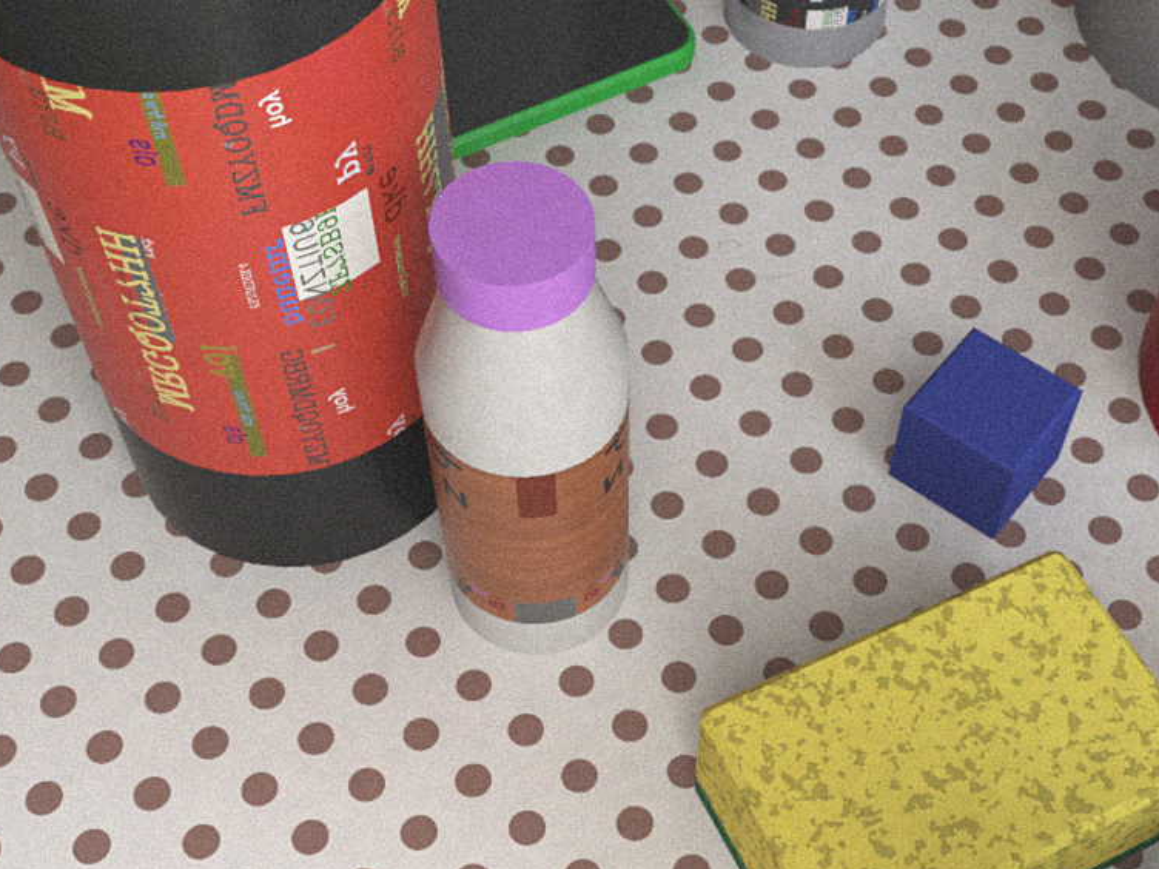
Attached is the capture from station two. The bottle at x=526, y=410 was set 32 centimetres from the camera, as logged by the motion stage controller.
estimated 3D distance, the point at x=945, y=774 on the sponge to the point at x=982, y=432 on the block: 9 centimetres
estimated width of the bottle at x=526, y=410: 4 centimetres
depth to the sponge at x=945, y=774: 34 centimetres
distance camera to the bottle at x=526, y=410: 32 centimetres
